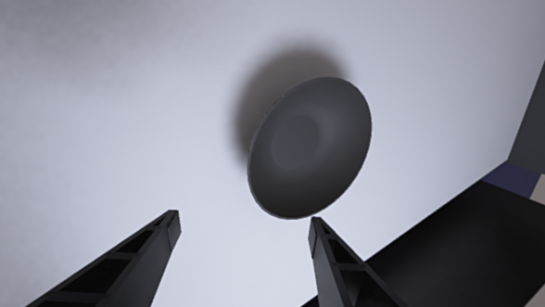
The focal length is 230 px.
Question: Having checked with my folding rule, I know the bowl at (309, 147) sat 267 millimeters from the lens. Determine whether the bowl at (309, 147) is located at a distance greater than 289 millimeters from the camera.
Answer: no

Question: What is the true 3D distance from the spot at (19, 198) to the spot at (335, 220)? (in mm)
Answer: 340 millimeters

